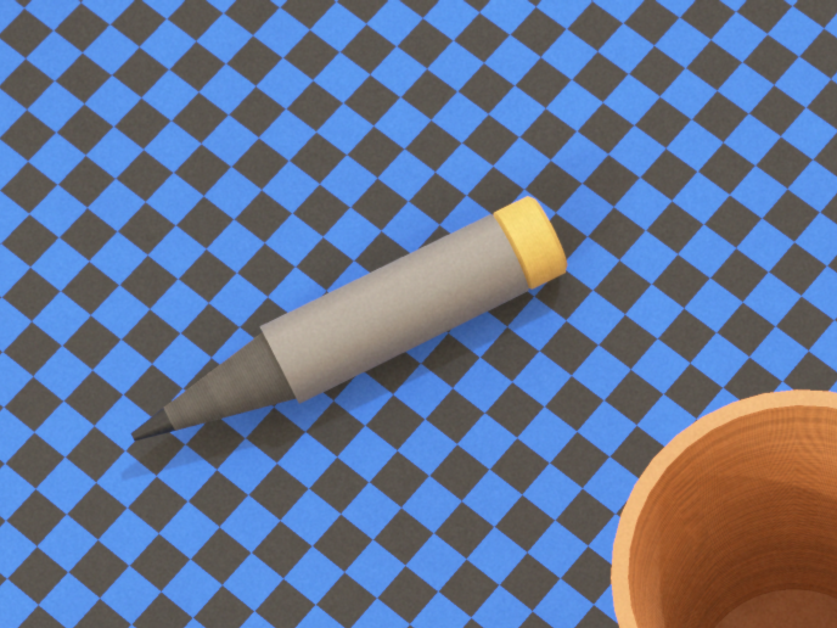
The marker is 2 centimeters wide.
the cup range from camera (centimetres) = 58
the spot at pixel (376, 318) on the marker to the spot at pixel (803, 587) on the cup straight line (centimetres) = 12
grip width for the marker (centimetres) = 2
